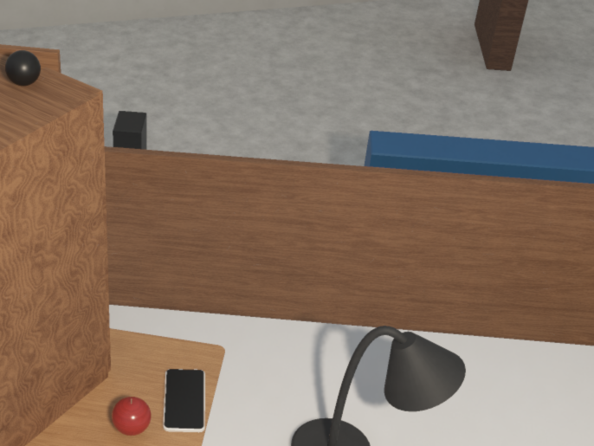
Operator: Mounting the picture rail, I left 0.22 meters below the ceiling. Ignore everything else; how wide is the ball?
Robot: 0.05 meters
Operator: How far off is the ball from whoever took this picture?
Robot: 1.52 meters
